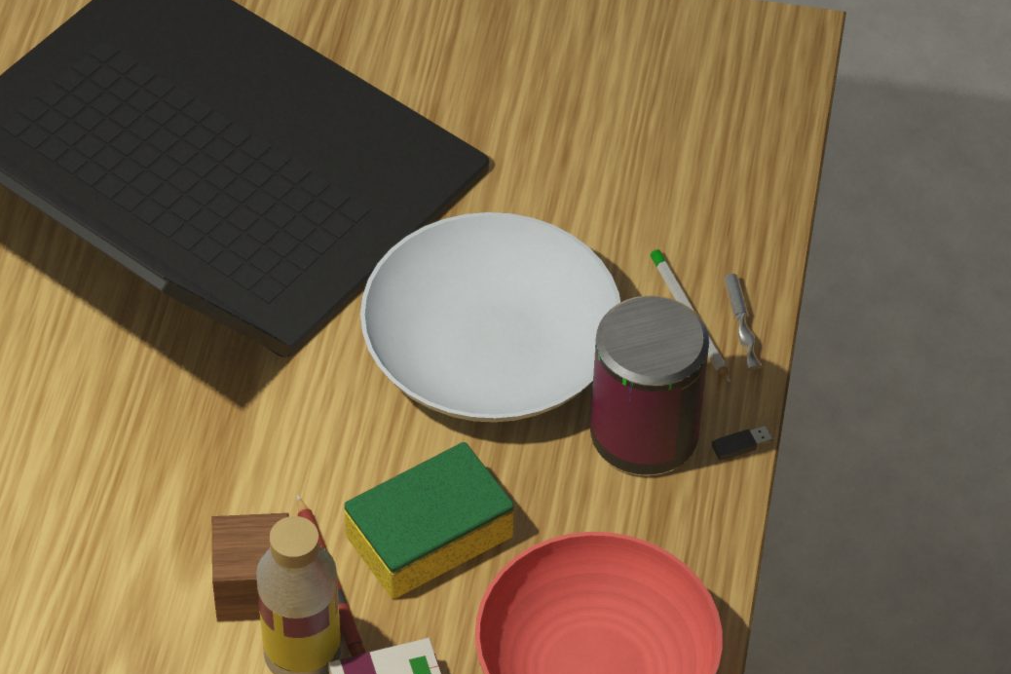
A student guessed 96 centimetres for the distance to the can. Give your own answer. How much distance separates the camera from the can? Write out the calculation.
Actual span: about 12.5 cm
Endpoints: (637, 474), (657, 296)
Span in pixels = sqrt((657 - 637)^2 + (474 - 296)^2) = 179 px
Focal length: about 3030 px
Distance from the camera = focal length * actual span / span in pixels = 3030 * 12.5 / 179 = 211.6 cm
